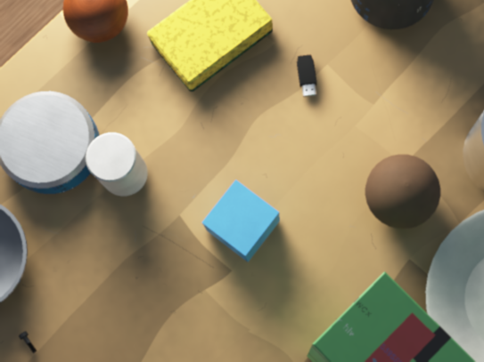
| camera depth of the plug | 866 millimetres |
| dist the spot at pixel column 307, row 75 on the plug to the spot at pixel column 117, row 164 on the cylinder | 188 millimetres |
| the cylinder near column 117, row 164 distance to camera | 791 millimetres |
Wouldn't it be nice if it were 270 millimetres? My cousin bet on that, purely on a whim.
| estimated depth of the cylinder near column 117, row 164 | 791 millimetres |
